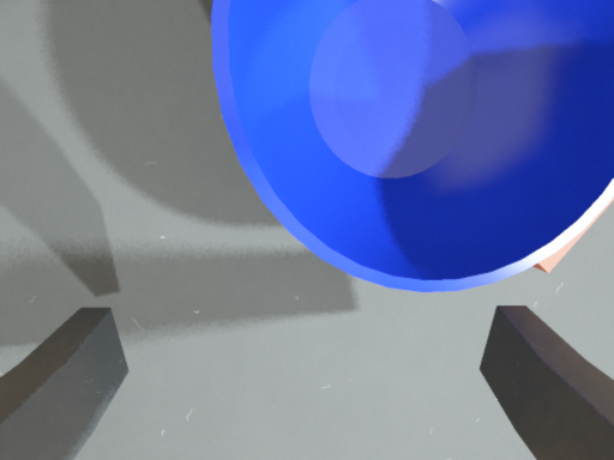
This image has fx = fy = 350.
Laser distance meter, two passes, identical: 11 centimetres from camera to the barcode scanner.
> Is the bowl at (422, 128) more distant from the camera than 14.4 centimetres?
no
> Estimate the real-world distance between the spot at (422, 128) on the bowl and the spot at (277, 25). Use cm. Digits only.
5.5
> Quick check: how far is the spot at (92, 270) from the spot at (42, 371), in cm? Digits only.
4.3
